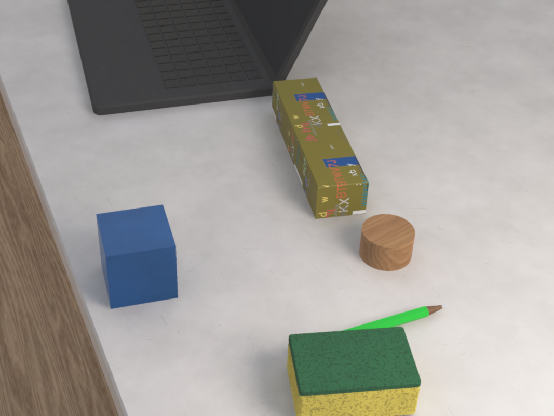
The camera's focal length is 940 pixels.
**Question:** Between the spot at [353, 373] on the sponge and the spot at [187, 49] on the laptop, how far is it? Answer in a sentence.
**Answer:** It comes to 55.8 cm.

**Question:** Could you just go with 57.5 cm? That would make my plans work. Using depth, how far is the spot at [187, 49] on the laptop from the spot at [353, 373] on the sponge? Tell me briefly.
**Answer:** ~55.8 cm

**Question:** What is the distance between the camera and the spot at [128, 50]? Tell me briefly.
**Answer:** 112.2 cm.

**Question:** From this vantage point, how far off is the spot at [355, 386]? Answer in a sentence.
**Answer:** The depth is 68.2 cm.

